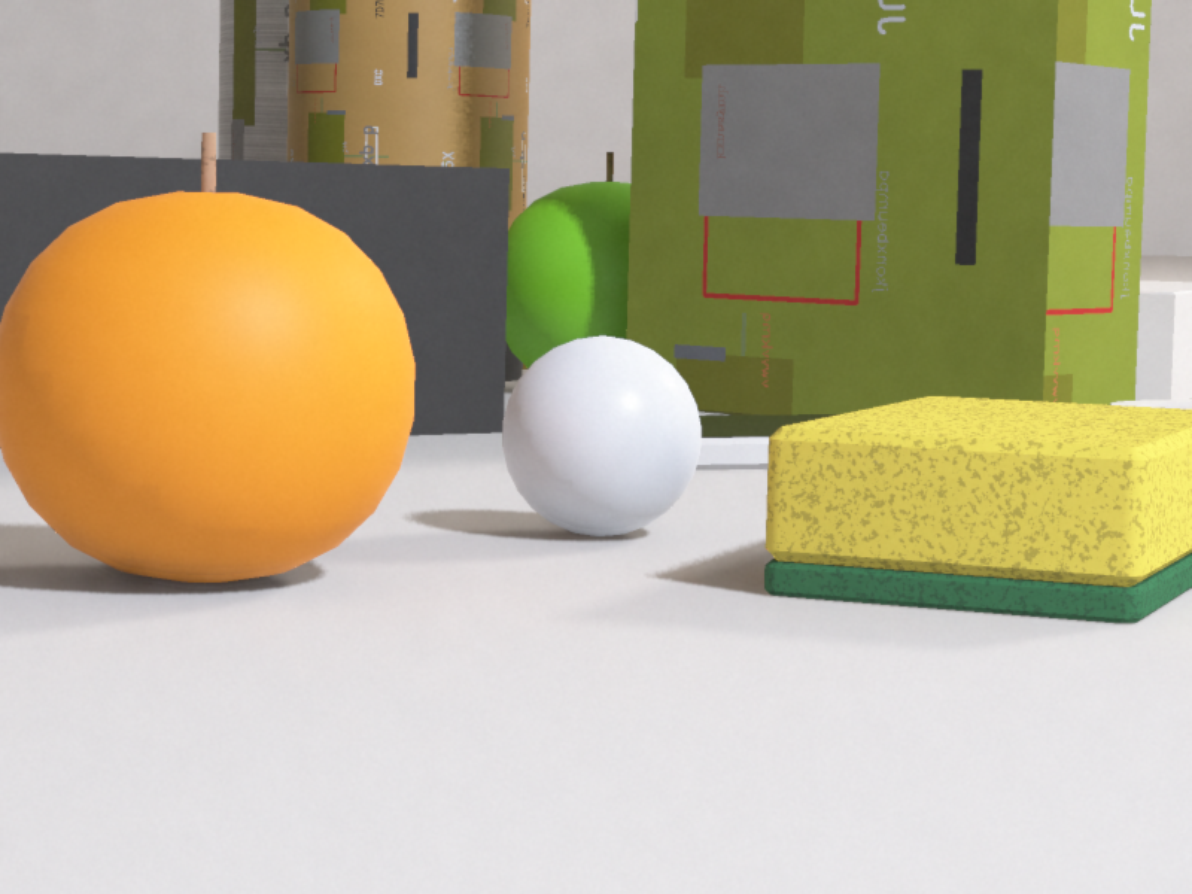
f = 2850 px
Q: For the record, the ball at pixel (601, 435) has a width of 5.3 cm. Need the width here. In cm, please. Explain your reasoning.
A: Real size ≈ 5.3 cm (your figure)
There's nothing to calculate: the width is 5.3 cm.
